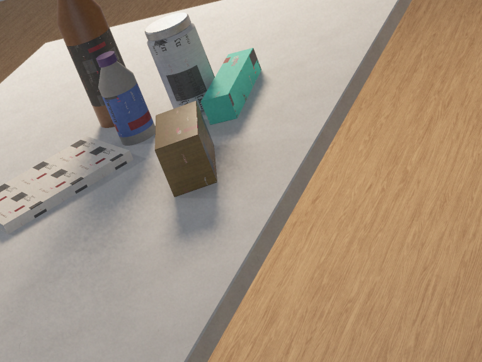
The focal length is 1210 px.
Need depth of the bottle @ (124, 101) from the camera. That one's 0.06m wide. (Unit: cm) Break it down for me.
Actual span ≈ 6.0 cm, as given
Edge pixels: (106, 104), (140, 90)
Apparent span = √((140 − 106)² + (104 − 90)²) = 37 px
Distance = focal length × actual span / apparent span = 1210 × 6.0 / 37 = 196.2 cm
